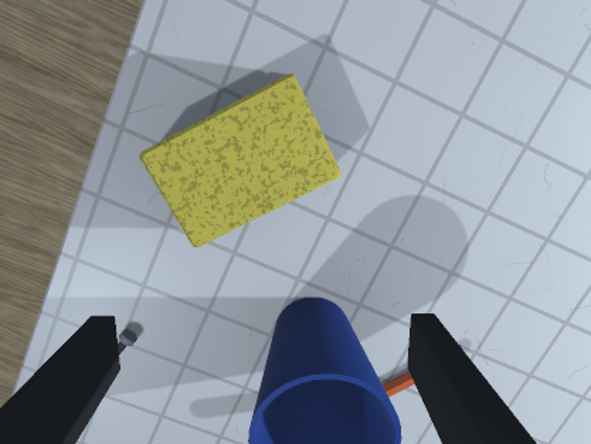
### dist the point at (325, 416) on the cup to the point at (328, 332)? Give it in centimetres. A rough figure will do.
Approx. 6 cm

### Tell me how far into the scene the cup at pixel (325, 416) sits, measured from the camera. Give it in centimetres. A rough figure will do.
Approx. 29 cm

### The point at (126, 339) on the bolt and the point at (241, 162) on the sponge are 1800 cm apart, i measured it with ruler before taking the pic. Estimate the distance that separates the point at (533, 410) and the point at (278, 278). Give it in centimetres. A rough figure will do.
Approx. 22 cm

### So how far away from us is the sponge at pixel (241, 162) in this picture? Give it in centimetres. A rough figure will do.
Approx. 26 cm

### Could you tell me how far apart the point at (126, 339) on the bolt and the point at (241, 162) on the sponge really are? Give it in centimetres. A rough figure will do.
About 15 cm, going by the photo. Is 1800 cm a typo?

